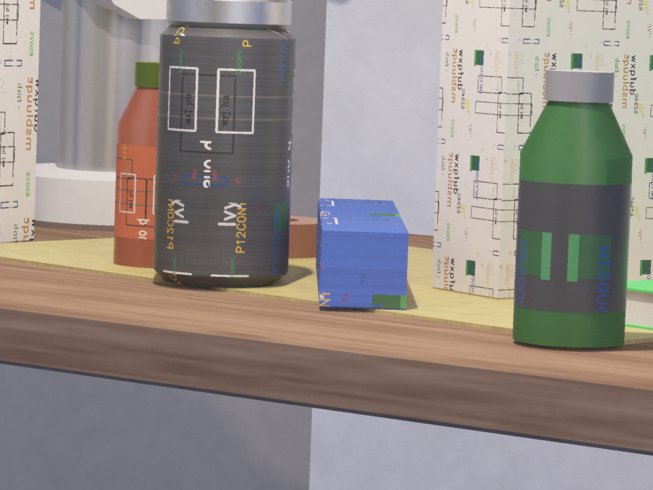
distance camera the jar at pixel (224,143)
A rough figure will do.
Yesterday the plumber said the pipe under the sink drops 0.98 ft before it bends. The jar at pixel (224,143) sits about 5 ft away.
